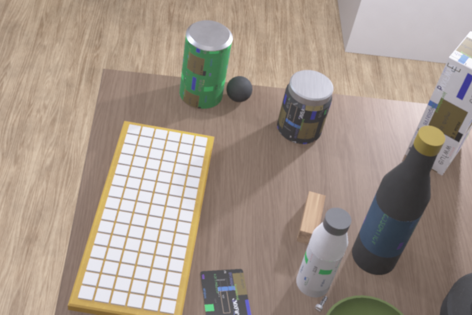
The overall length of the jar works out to 10.8 centimetres.
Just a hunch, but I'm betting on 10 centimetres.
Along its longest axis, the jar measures 10.8 centimetres.
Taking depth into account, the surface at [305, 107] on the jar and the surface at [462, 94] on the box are 21.1 centimetres apart.
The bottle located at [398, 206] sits 85 centimetres from the camera.
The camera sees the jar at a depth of 103 centimetres.
